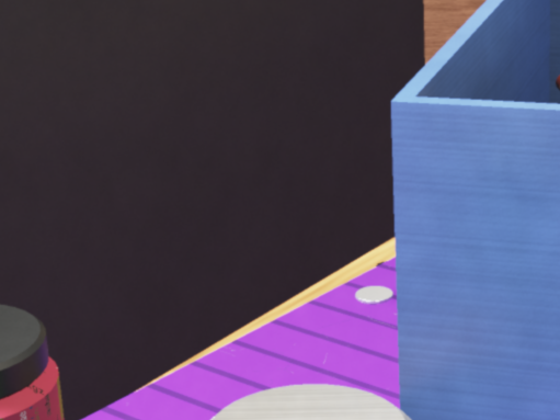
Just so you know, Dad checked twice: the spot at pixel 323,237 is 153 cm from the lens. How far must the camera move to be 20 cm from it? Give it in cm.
133 cm

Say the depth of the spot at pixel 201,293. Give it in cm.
Around 139.5 cm

